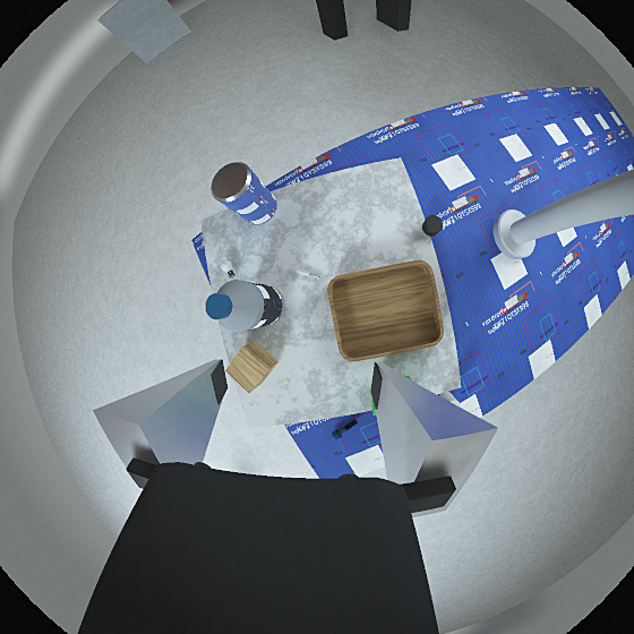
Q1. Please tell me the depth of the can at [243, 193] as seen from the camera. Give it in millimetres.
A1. 301

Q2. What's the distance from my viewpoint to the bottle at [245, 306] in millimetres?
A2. 294

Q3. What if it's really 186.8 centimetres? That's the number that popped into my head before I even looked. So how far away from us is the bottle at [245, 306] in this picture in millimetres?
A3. 294

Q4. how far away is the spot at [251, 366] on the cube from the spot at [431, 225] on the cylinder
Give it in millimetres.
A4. 360

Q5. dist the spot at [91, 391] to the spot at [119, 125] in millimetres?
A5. 2304

